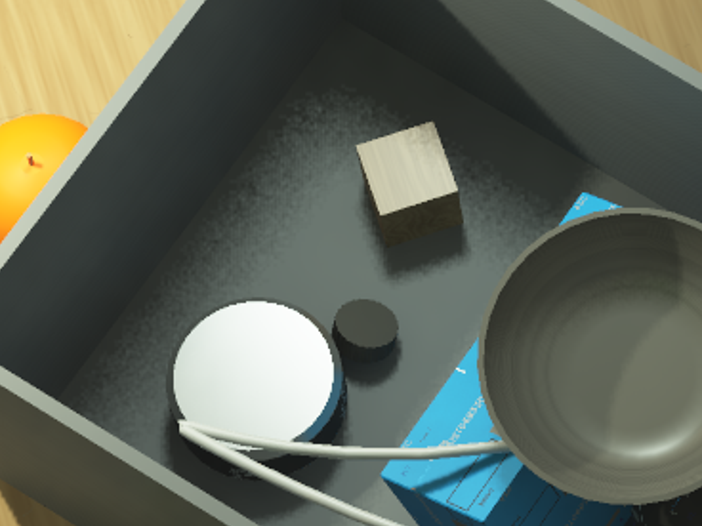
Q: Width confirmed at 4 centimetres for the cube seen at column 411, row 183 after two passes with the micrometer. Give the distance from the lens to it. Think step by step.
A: Real span = 4.0 cm (your figure)
Edge pixels: (371, 197), (449, 171)
Apparent span = sqrt((449 - 371)**2 + (197 - 171)**2) = 82 px
Focal length ~ 4740 px
Depth = focal length * real span / apparent span = 4740 * 4.0 / 82 = 231.2 cm
